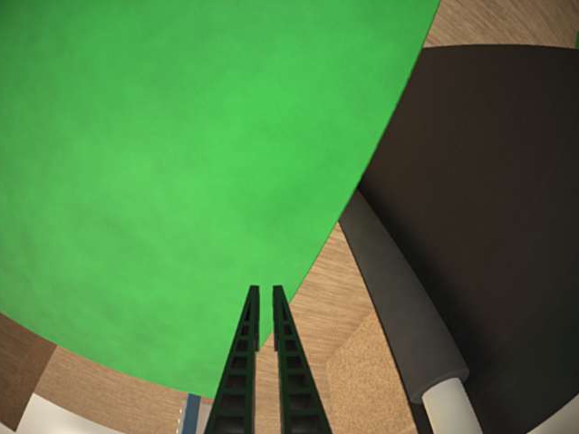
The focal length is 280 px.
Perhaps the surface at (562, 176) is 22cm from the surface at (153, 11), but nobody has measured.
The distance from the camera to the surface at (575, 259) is 20.7cm.
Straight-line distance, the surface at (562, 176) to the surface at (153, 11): 47.2cm.
